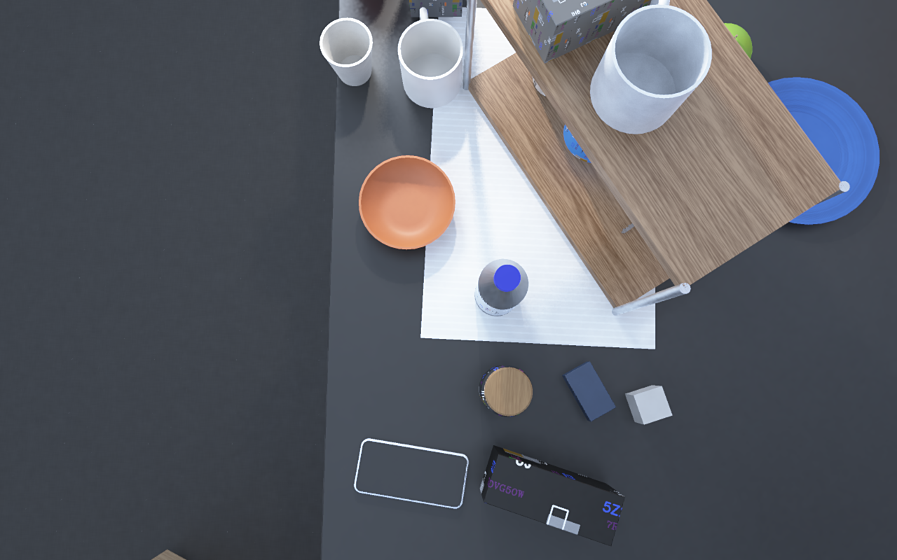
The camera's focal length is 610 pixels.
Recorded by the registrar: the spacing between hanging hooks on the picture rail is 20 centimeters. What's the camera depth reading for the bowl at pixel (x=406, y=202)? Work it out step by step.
Physical size ~ 13.4 cm
Endpoints: (359, 202), (455, 202)
Size in the image = 455 - 359 = 96 px
Distance = focal length * physical size / size in the image = 610 * 13.4 / 96 = 85.1 cm
